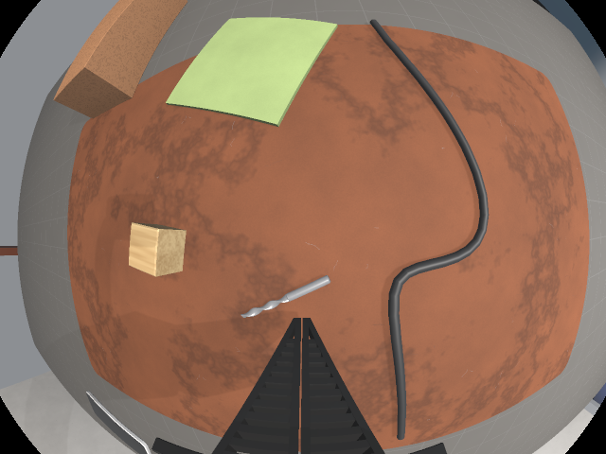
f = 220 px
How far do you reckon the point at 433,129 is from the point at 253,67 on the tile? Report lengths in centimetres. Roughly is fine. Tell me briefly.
It's about 13 cm.
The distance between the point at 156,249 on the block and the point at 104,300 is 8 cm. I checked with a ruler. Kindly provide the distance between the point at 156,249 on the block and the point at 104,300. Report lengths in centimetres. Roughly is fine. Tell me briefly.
8 cm
